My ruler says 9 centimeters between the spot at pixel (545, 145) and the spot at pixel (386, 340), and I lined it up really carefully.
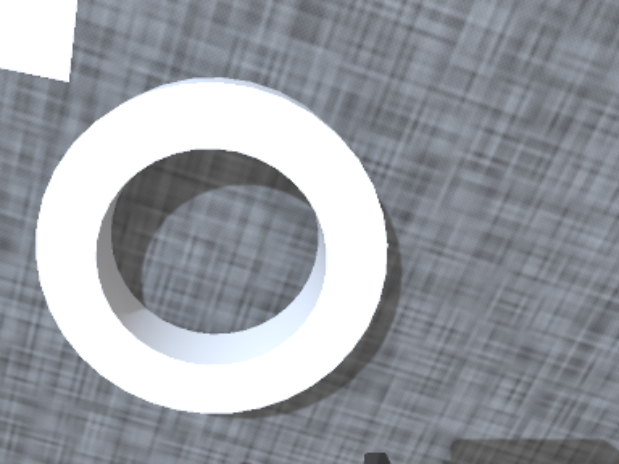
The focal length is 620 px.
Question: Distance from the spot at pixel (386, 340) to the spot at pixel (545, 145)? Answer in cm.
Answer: 9 centimeters

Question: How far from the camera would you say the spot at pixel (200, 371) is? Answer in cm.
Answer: 21.2 centimeters

